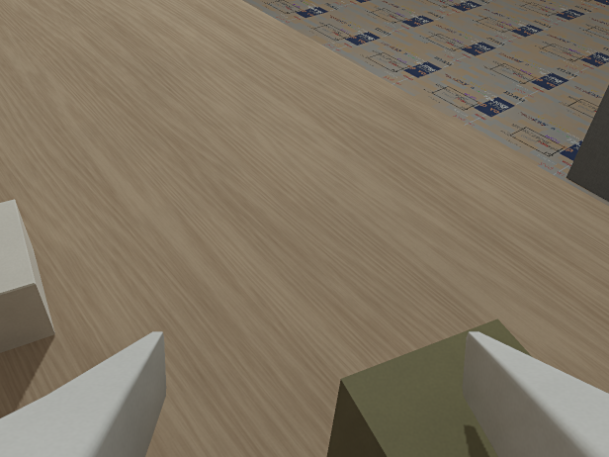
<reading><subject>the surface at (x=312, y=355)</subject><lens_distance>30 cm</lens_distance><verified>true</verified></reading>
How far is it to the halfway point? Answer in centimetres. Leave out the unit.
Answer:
15
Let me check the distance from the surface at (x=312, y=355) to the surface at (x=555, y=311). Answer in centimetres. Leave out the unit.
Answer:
14.6
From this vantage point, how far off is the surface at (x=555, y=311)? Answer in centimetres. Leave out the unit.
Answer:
33.4
